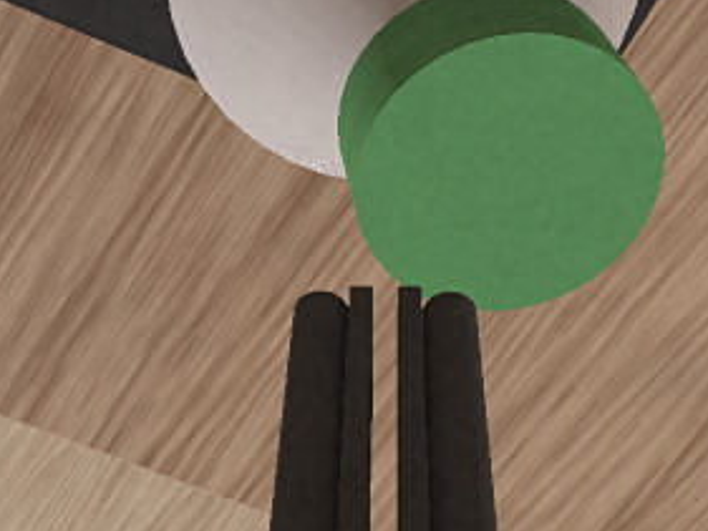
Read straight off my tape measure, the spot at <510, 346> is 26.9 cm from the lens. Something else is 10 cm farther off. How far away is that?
36.9 cm.

